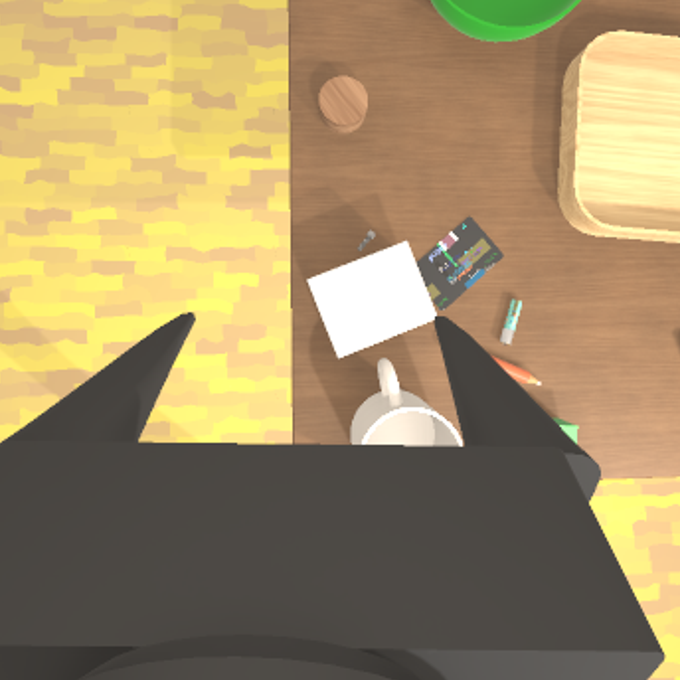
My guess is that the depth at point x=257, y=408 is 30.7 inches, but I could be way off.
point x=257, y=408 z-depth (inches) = 50.1
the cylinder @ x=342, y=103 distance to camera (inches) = 16.1
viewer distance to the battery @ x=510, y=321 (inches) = 17.3
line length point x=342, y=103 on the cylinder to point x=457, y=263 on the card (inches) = 7.5
